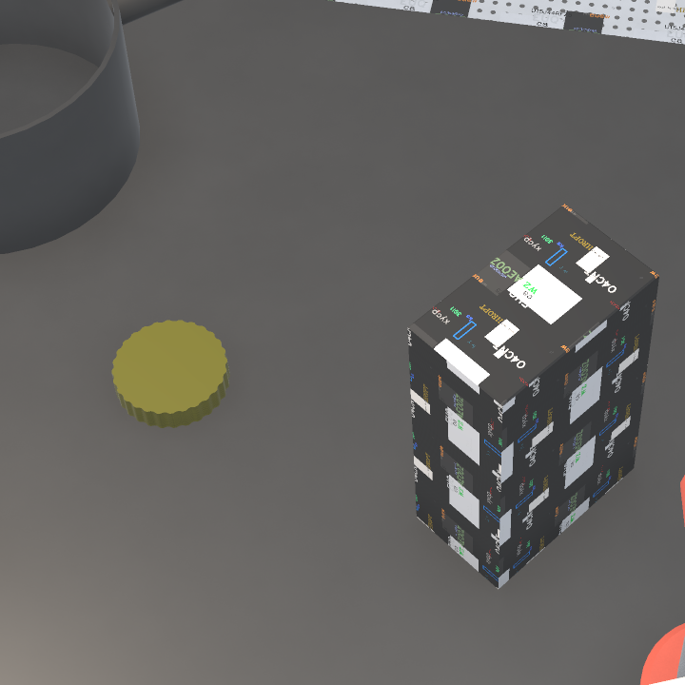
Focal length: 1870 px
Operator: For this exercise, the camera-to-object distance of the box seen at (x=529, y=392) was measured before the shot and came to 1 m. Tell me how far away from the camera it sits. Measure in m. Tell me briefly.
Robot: The box seen at (x=529, y=392) has a depth from the camera of 1 m.
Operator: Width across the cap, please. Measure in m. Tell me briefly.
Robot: The cap measures 0.074 m across.
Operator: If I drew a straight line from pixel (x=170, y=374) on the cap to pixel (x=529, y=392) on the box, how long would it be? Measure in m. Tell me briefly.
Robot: Pixel (x=170, y=374) on the cap and pixel (x=529, y=392) on the box are 0.319 m apart.
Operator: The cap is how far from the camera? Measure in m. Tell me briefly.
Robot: Measured from the camera, the cap is 1.218 m away.
